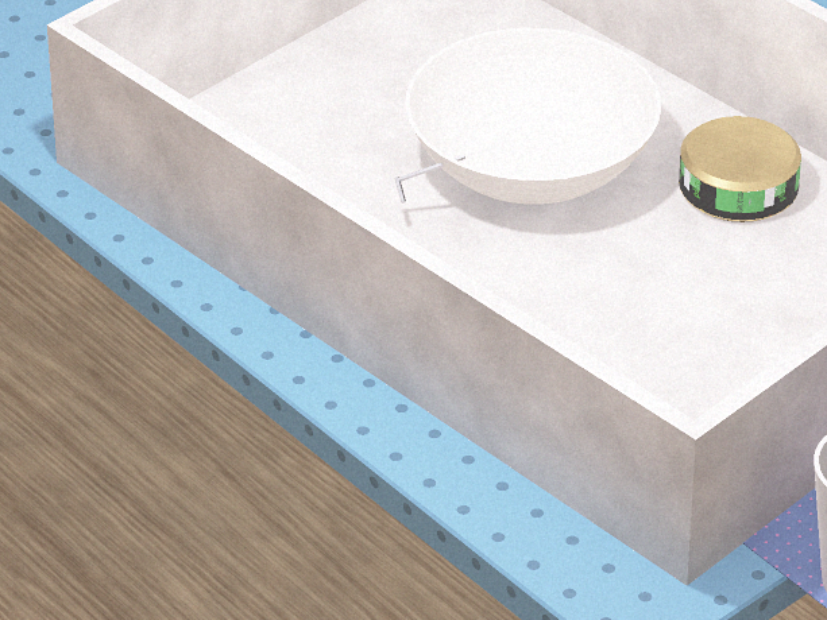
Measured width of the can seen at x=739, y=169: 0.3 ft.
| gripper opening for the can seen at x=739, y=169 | 0.3 ft |
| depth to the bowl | 9.1 ft |
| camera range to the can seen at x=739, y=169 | 8.8 ft |
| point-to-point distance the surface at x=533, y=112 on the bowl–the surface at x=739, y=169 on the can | 0.6 ft |
